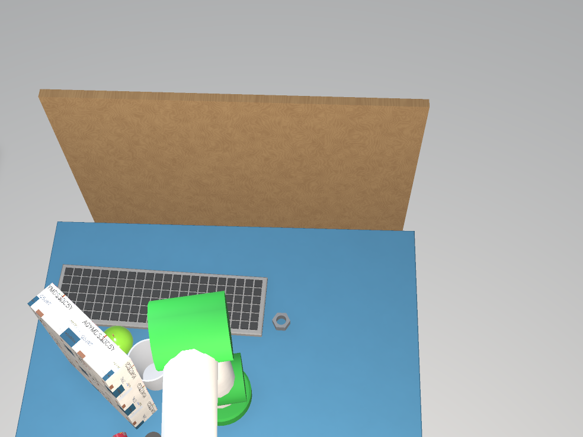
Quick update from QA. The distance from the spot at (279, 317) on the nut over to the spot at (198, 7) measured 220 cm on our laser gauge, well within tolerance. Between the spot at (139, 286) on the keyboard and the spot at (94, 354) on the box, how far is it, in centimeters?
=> Approx. 47 cm
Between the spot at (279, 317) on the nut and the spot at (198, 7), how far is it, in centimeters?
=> 220 cm
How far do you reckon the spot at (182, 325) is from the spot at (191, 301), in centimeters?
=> Approx. 4.7 cm
